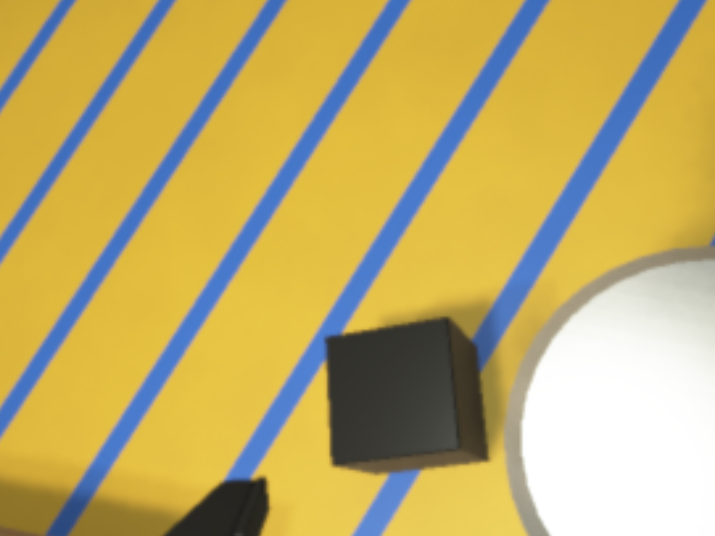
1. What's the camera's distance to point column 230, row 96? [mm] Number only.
331
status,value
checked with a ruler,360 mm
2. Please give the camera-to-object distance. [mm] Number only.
360
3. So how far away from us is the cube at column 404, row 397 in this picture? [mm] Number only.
235
